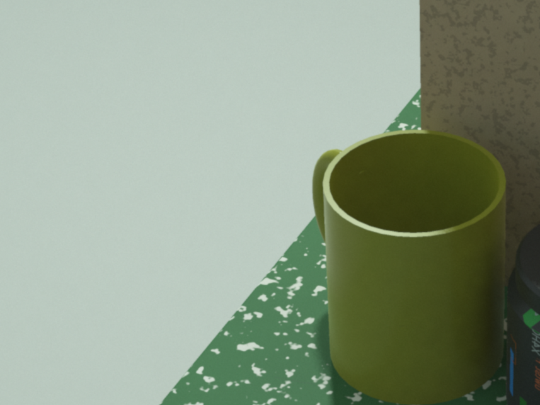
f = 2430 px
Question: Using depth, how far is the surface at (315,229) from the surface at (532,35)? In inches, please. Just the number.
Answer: 8.1

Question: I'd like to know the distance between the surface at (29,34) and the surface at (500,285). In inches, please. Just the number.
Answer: 68.5

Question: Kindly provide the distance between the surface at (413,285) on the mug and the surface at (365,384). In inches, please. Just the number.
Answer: 3

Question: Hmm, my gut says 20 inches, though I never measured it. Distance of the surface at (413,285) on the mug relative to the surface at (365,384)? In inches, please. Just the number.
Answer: 3

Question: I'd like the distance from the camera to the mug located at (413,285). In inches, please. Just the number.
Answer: 46.2

